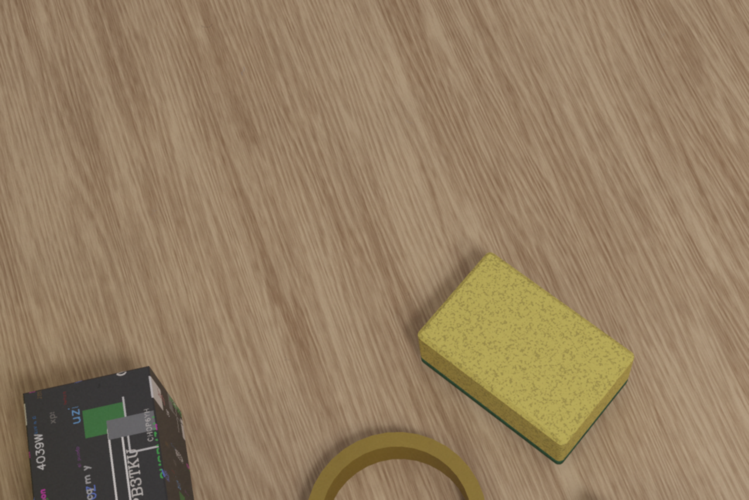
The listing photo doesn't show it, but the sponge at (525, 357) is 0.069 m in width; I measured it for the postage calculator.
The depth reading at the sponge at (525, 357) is 0.687 m.
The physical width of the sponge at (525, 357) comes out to 0.069 m.
